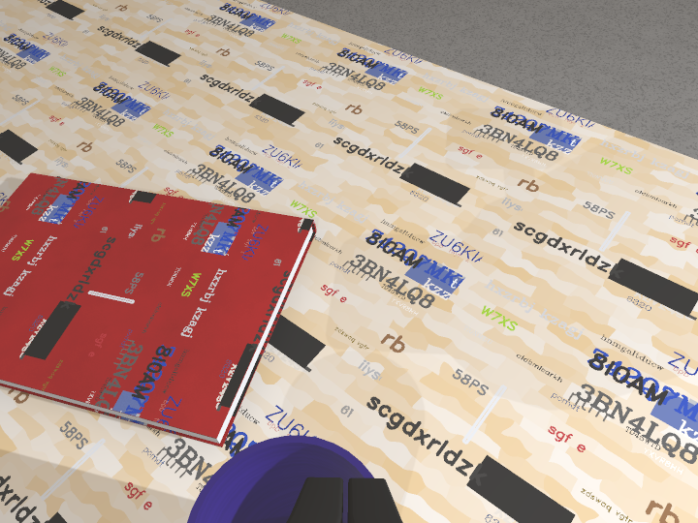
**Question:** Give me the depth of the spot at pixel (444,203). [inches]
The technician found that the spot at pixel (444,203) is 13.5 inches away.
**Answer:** 13.5 inches

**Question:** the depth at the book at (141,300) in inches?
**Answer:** 12.1 inches

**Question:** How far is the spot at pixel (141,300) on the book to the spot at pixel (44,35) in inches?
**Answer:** 12.6 inches

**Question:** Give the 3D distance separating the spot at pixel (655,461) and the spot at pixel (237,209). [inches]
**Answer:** 9.3 inches

